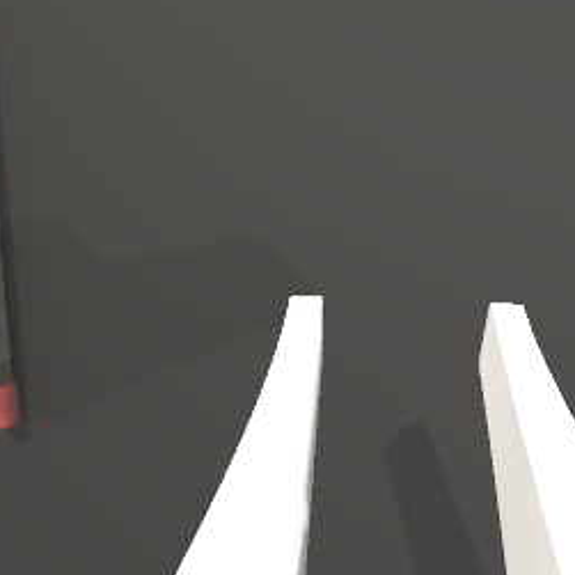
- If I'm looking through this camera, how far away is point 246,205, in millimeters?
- 175 millimetres
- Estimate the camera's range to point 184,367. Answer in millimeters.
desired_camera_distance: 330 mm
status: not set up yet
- 189 millimetres
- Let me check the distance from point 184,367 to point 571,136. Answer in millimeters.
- 114 millimetres
